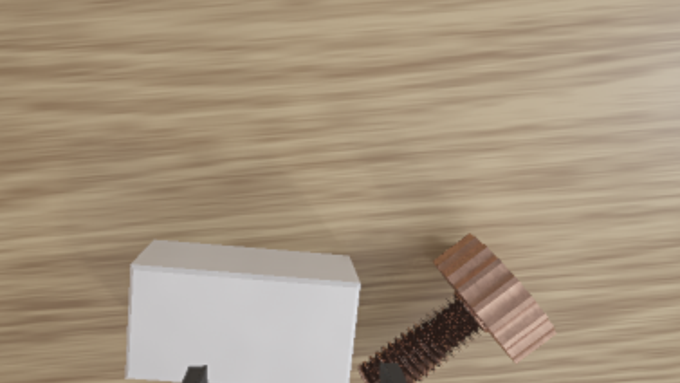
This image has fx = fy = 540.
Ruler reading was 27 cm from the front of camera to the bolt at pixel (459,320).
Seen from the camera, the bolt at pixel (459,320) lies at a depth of 27 cm.
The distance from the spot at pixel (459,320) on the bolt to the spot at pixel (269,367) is 9.5 cm.
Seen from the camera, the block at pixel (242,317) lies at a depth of 24.8 cm.
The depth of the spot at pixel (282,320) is 25.1 cm.
